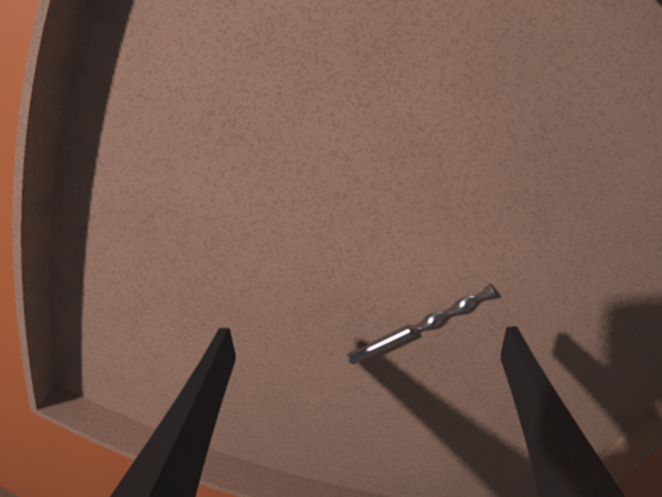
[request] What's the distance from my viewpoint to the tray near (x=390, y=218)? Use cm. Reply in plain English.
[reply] The tray near (x=390, y=218) has a depth from the camera of 14.6 centimetres.
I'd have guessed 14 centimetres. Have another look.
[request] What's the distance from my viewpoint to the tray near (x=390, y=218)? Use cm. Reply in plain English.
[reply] The distance from the camera to the tray near (x=390, y=218) is 14.6 centimetres.
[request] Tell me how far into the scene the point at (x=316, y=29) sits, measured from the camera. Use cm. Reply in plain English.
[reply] The z-distance from the camera to the point at (x=316, y=29) is 11.9 centimetres.
